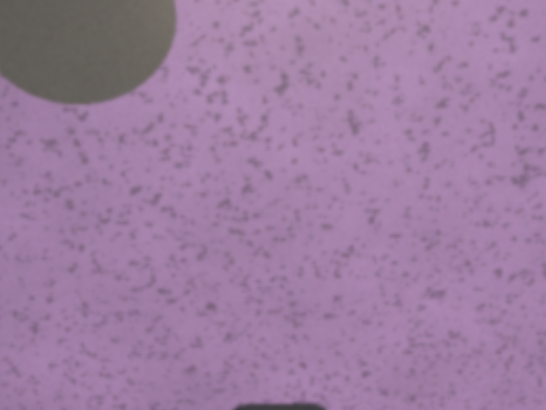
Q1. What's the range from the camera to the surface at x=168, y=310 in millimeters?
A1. approximately 357 mm

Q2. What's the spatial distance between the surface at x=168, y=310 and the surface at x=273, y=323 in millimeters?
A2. approximately 42 mm

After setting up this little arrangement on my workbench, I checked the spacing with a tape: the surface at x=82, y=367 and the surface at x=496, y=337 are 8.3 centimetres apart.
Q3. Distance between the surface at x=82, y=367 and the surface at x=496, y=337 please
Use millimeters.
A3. 83 mm

